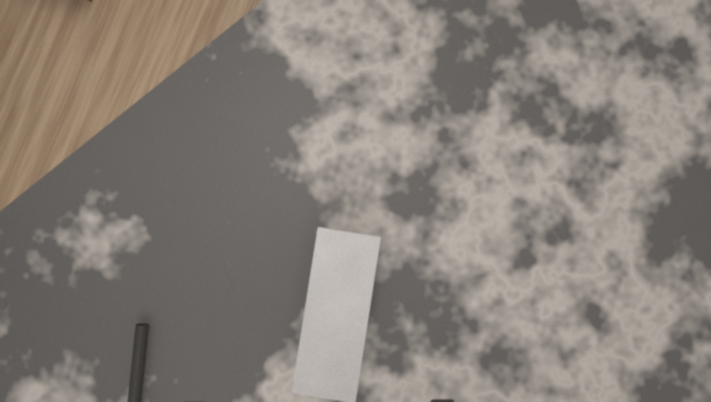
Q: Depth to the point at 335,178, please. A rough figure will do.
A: 26 cm
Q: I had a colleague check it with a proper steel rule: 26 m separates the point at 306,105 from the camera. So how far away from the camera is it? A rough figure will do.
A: It looks closer to 26 cm, so I'd double-check that 26 m.
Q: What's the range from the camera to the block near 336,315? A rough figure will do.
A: 24 cm
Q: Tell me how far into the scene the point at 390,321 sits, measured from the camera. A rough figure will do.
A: 26 cm
